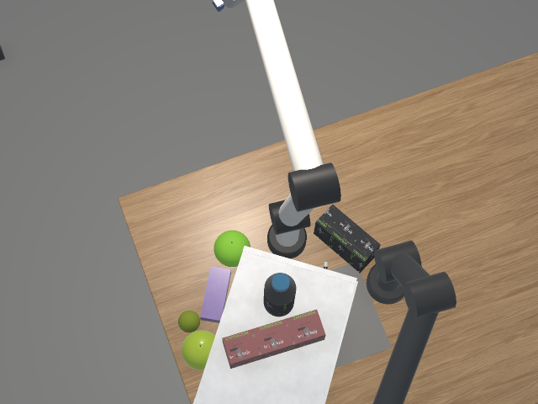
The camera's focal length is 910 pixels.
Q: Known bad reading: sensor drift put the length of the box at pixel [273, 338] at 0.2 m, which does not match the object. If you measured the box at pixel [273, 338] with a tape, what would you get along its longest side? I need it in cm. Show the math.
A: Depth ≈ 159.1 cm
Endpoints: (226, 353), (321, 324)
Apparent span = √((321 - 226)² + (353 - 324)²) = 99 px
Real span = depth × apparent span / focal length = 159.1 × 99 / 910 = 17.3 cm
